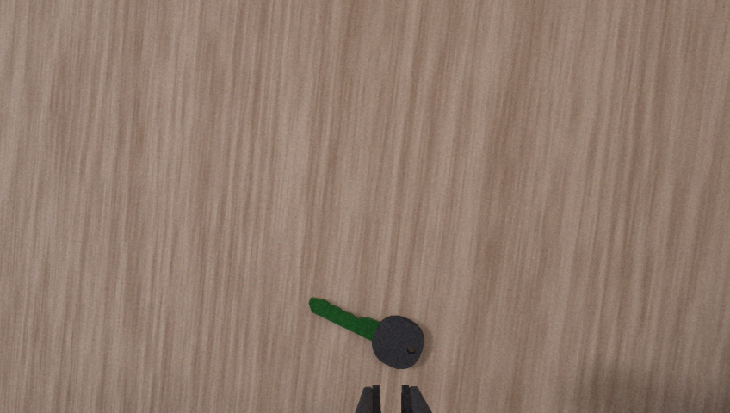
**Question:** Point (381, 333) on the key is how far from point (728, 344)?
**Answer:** ~13.5 cm

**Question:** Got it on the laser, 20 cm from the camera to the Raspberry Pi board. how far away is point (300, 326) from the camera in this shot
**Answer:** ~20.5 cm

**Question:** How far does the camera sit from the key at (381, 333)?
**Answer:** ~19.3 cm

